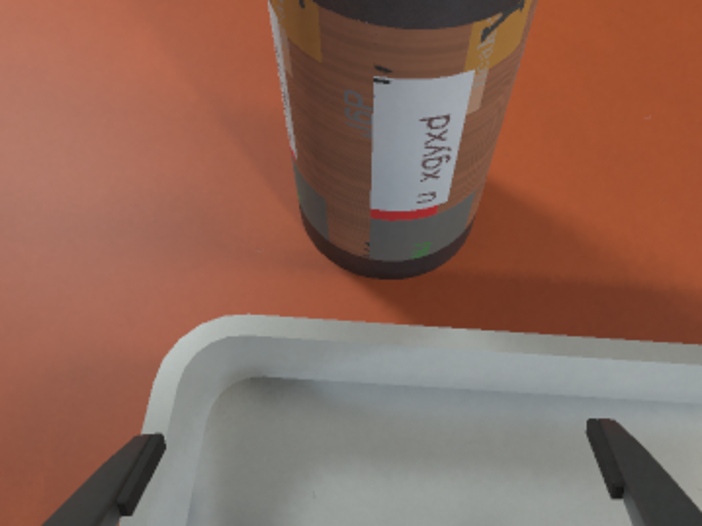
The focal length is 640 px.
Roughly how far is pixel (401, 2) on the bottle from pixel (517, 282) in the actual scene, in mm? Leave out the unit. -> 134
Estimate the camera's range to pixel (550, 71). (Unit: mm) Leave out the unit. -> 289
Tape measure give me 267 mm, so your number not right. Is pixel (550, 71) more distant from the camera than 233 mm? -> yep
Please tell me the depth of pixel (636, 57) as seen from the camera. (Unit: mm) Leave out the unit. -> 271
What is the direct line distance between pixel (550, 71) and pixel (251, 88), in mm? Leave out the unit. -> 125
